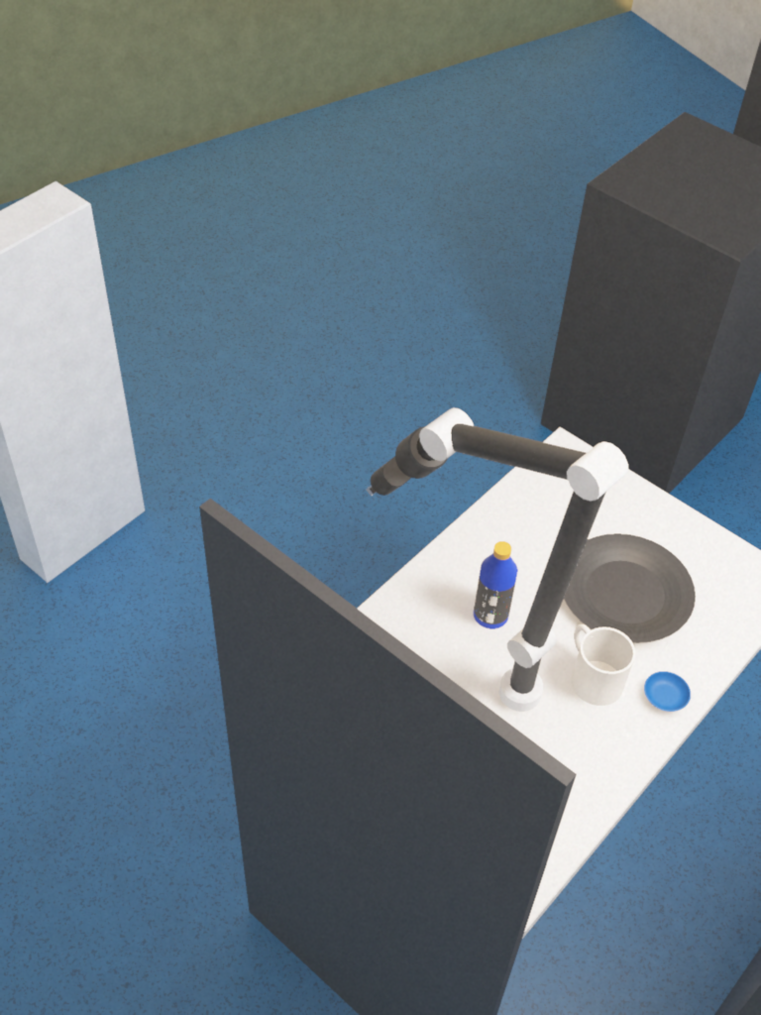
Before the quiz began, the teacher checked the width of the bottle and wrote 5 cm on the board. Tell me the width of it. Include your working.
Physical size = 5.0 cm (as stated)
There's nothing to calculate: the width is 5.0 cm.
